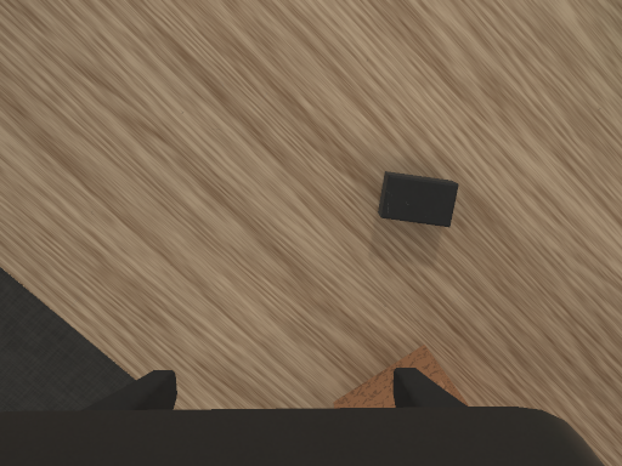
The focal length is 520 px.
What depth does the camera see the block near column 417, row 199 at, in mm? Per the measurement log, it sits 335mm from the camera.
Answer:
335
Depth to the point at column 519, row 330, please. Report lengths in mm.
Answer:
378
